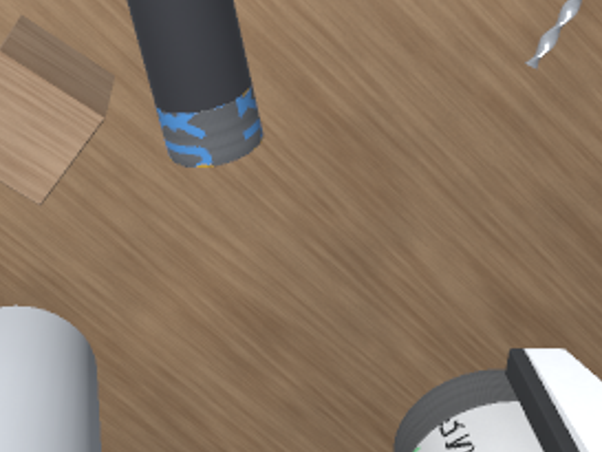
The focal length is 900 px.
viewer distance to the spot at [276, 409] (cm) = 30
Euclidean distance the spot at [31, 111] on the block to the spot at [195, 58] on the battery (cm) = 4
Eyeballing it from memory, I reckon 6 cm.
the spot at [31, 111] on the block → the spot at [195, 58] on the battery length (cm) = 4
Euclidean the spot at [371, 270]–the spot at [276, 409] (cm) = 6
